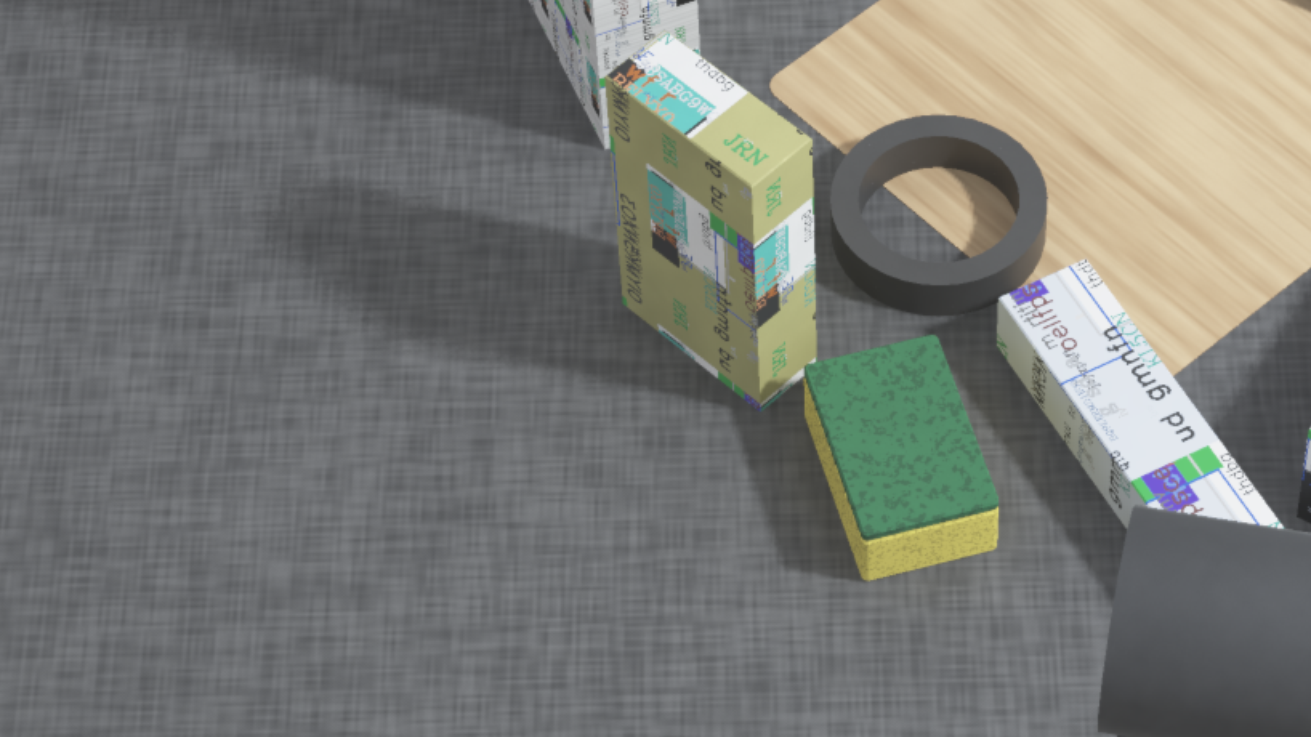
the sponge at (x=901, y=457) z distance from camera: 1.9 meters
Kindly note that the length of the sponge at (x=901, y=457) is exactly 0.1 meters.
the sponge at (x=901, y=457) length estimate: 0.1 meters
